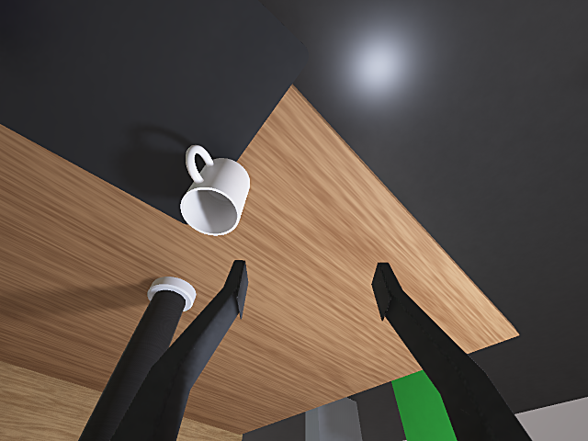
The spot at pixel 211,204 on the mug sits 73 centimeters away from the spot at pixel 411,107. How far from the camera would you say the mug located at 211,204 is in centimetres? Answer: 28.1
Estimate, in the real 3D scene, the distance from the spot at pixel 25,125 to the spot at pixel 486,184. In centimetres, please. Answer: 114.6
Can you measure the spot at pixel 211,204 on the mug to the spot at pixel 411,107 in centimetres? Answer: 73
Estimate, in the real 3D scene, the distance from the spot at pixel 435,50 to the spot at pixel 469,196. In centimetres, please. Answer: 51.3
